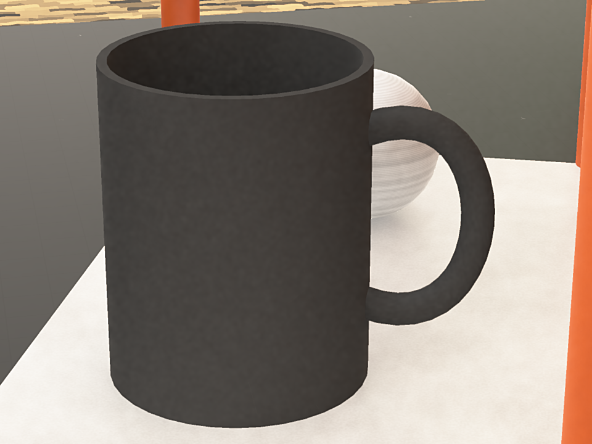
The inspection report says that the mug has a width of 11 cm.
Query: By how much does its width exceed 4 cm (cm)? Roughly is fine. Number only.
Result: 7
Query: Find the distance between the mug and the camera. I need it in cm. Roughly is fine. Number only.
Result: 43
